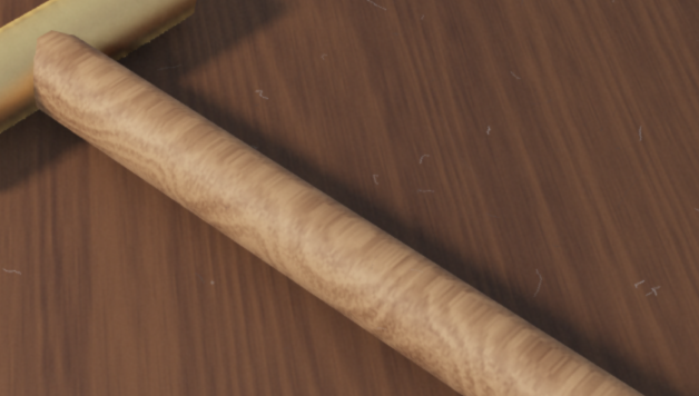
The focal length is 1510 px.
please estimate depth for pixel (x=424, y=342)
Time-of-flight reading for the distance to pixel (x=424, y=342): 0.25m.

0.25m

